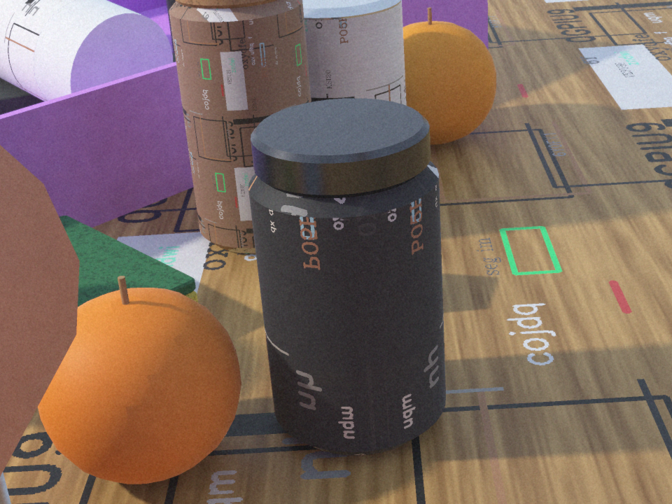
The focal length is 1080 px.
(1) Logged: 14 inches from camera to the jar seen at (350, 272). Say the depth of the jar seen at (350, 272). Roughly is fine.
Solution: 14 inches
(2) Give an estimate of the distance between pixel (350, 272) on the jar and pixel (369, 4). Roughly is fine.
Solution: 10 inches
